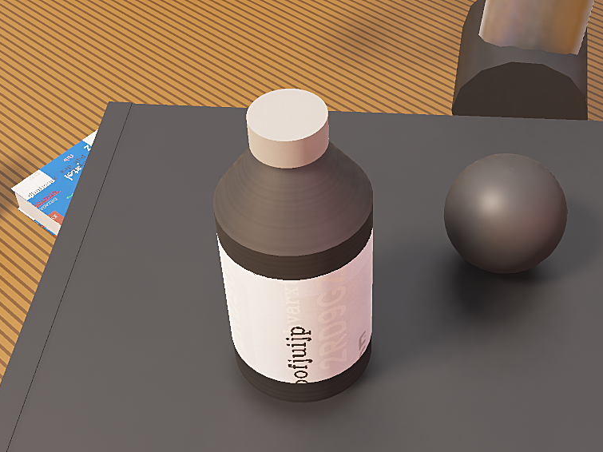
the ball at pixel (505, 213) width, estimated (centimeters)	5.5
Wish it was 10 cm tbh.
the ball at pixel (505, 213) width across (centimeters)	5.5
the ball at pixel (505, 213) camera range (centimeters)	45.7
